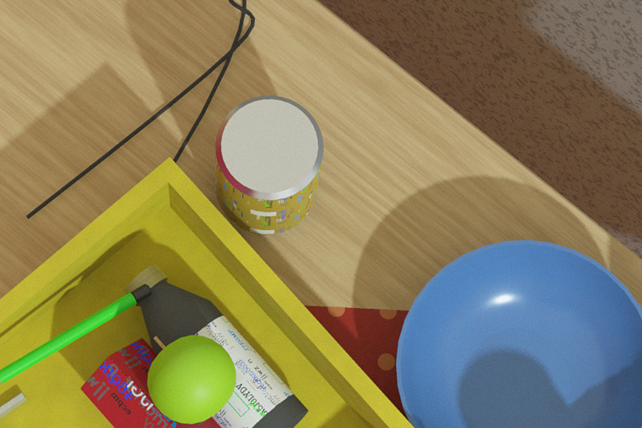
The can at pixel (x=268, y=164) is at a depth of 1.48 m.
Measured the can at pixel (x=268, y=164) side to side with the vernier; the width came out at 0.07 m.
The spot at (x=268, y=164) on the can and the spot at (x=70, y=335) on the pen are 0.18 m apart.
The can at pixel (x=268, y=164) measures 0.07 m across.
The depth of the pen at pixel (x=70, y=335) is 1.46 m.
